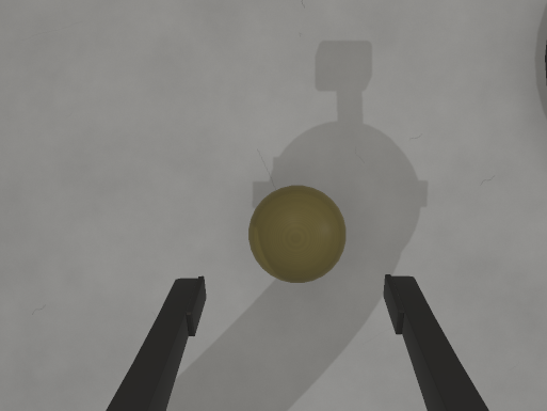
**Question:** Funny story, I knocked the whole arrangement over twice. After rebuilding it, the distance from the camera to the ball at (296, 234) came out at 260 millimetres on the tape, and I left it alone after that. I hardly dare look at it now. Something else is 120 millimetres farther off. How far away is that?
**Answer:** 380 millimetres

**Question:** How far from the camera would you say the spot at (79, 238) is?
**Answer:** roughly 341 millimetres

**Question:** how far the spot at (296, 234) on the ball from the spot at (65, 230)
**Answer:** roughly 195 millimetres

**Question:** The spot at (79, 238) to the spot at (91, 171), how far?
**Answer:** roughly 53 millimetres

